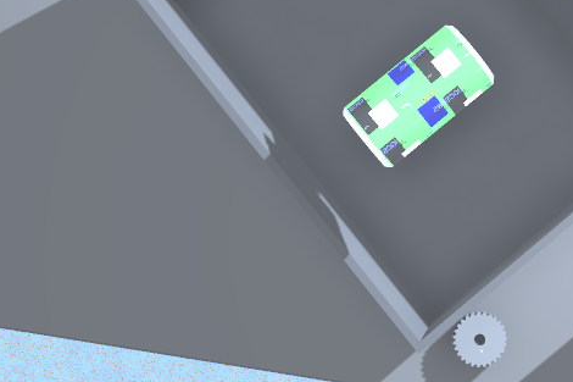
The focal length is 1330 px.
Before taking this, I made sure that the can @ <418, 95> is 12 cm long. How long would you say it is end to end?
12 cm.
